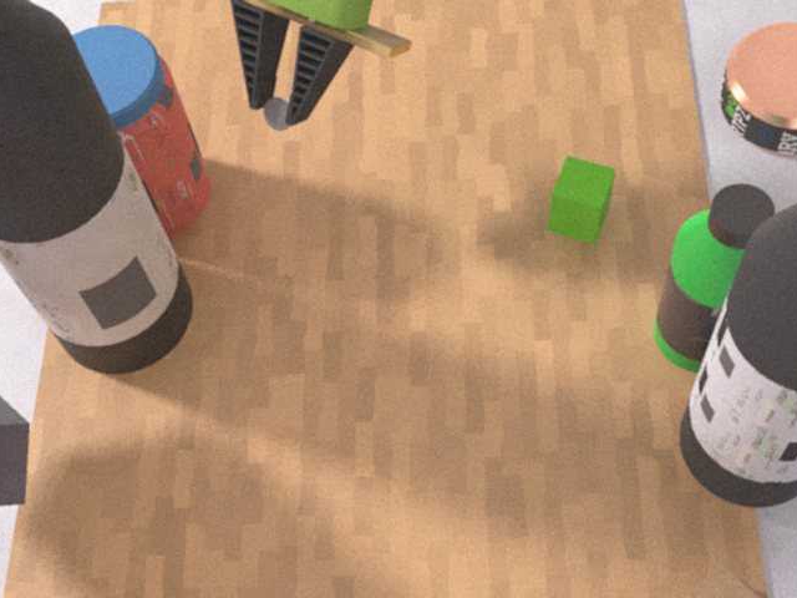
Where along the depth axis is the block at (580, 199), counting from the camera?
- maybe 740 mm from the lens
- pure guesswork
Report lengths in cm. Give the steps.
Real size ≈ 3.5 cm
Edges: (553, 191), (610, 208)
Size in pixels = sqrt((610 - 553)^2 + (208 - 191)^2) = 59 px
Focal length ≈ 1160 px
Distance = focal length * real size / size in pixels = 1160 * 3.5 / 59 = 68.8 cm
